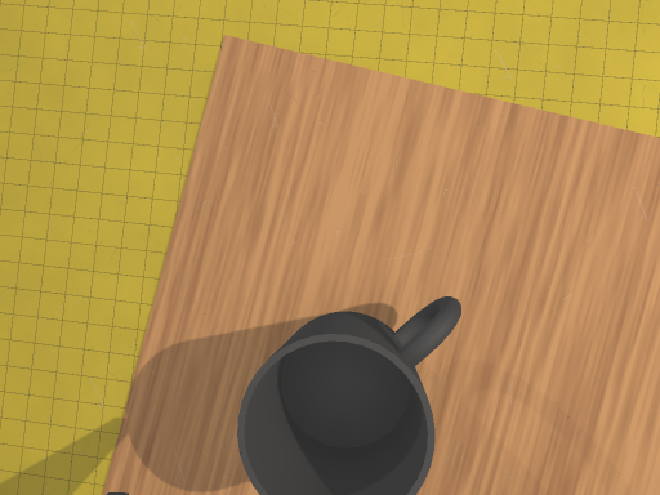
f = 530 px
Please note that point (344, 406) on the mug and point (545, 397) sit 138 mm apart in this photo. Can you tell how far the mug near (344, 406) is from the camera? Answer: 370 mm
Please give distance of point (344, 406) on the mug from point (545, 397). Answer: 138 mm
